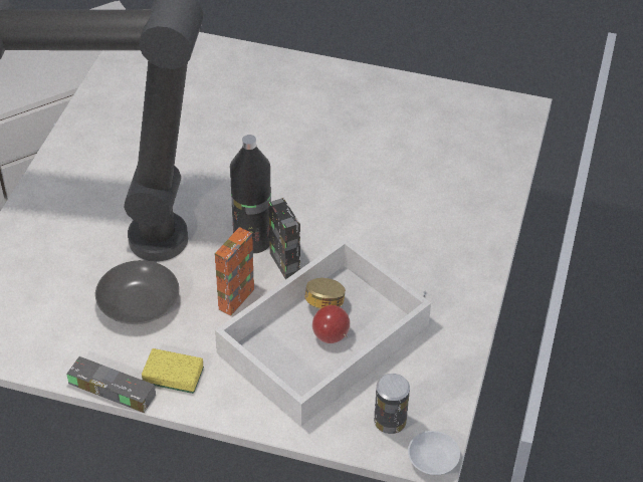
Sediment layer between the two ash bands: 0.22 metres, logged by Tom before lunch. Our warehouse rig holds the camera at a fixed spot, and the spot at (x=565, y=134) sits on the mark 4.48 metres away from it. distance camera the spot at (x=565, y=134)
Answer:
4.48 metres
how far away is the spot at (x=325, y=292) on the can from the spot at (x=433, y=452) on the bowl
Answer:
0.42 metres
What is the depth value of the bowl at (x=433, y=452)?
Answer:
2.6 metres
